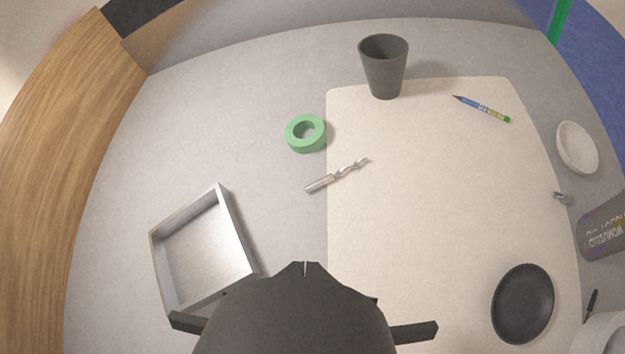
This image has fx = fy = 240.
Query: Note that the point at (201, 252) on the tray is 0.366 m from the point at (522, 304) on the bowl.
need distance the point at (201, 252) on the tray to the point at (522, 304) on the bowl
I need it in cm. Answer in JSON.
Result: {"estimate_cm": 36.6}
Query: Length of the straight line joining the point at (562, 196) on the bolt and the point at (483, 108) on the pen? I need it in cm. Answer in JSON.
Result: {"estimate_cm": 15.3}
